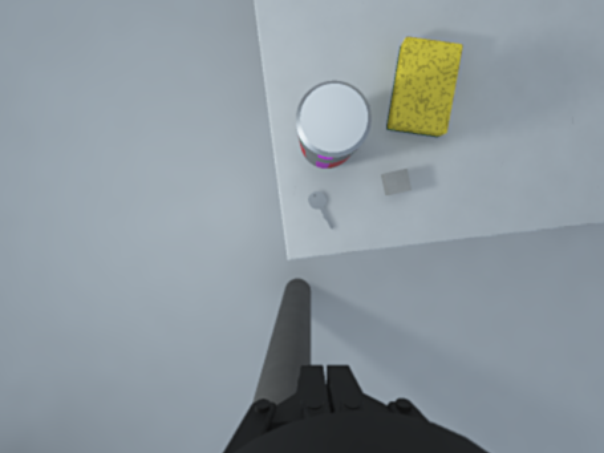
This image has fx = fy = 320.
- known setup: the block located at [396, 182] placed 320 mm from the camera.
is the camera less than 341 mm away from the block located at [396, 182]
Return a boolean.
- true
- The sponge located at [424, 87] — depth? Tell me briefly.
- 308 mm from the camera.
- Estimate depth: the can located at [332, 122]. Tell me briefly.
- Depth: 233 mm.
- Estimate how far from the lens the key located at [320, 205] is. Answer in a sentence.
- The depth is 339 mm.
